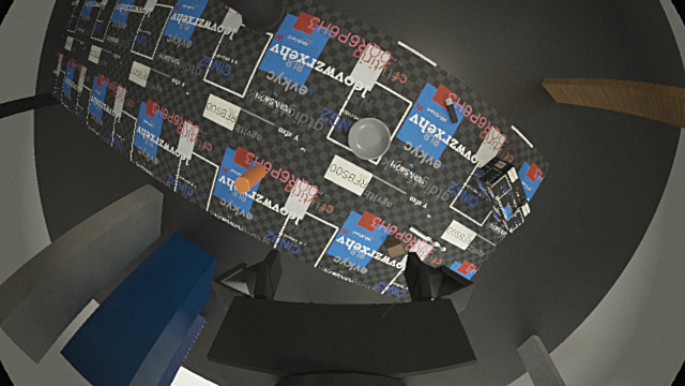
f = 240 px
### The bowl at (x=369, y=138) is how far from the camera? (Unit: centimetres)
Roughly 44 cm.

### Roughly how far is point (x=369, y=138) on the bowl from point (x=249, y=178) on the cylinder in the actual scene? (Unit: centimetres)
Roughly 23.4 cm.

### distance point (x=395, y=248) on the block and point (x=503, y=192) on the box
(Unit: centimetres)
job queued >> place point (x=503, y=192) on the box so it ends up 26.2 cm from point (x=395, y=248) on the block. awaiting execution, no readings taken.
Roughly 25.8 cm.

